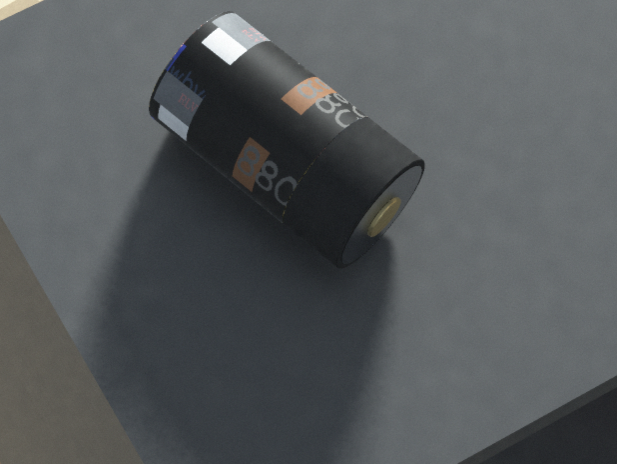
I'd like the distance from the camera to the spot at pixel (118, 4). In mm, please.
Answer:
The camera is separated from the spot at pixel (118, 4) by 574 millimeters.
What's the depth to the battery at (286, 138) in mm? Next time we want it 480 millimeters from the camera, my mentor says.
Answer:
The distance from the camera to the battery at (286, 138) is 525 millimeters.
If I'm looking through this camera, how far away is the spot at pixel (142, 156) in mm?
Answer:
The spot at pixel (142, 156) is at a depth of 556 millimeters.
